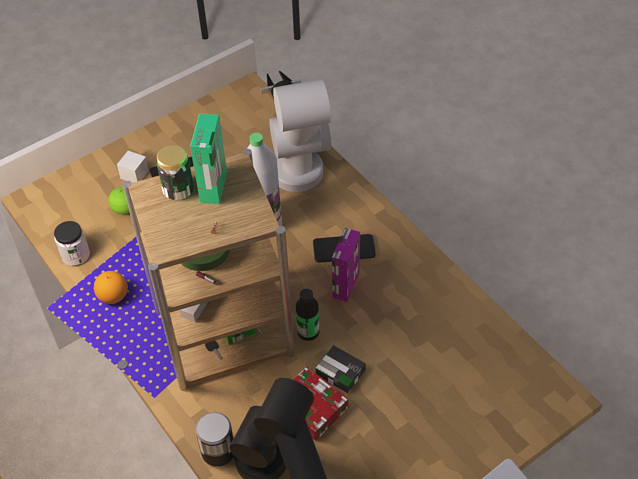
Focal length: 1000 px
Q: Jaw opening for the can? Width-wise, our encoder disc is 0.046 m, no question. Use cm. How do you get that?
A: Depth ~ 204.5 cm
Endpoints: (198, 442), (232, 436)
Size in pixels = sqrt((232 - 198)**2 + (442 - 436)**2) = 35 px
Real size = depth * size in pixels / focal length = 204.5 * 35 / 1000 = 7.2 cm
